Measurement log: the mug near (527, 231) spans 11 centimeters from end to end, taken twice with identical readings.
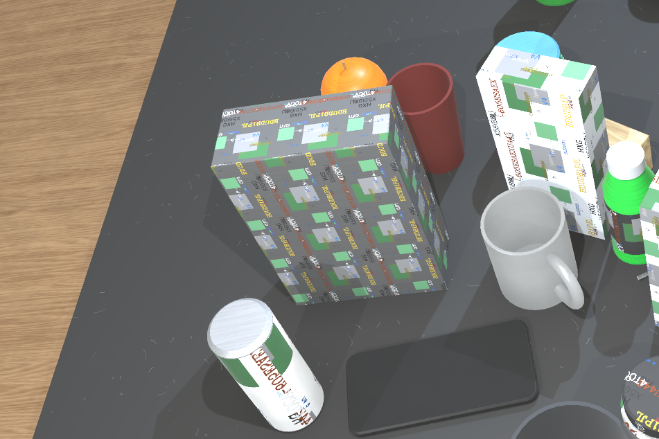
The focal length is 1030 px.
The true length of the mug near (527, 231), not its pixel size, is 11 centimeters.
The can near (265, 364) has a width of 5 centimeters.
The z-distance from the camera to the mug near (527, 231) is 94 centimeters.
